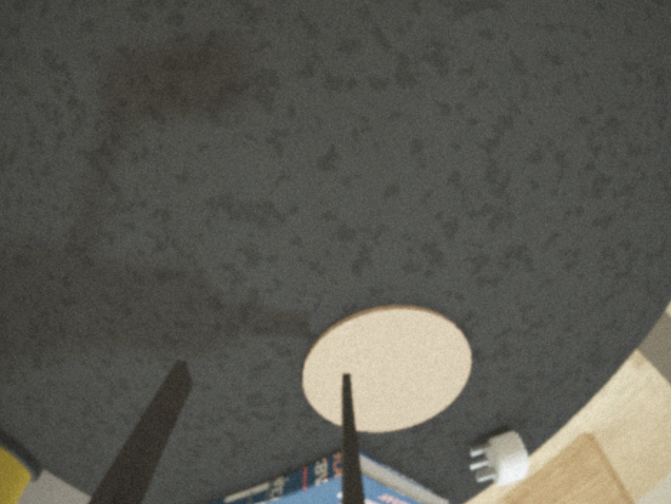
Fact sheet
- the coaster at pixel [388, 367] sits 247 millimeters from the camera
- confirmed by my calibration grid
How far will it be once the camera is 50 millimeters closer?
197 millimeters
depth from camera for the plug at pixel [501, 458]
266 millimeters
